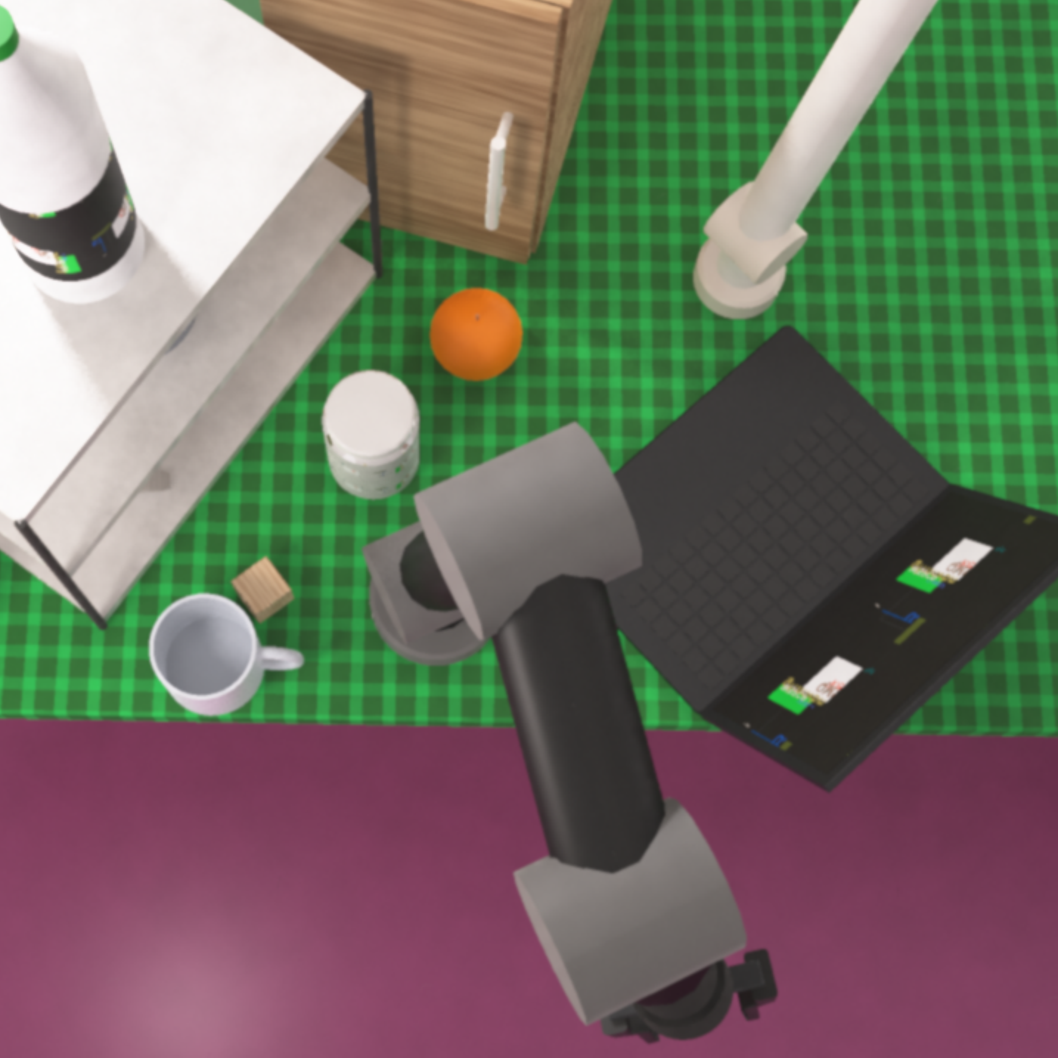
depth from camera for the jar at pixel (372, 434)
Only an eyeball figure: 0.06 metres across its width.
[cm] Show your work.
True span ≈ 7.6 cm
Edges: (325, 434), (418, 434)
Apparent span = 418 - 325 = 93 px
Focal length ≈ 1900 px
Depth = focal length · true span / apparent span = 1900 · 7.6 / 93 = 155.3 cm
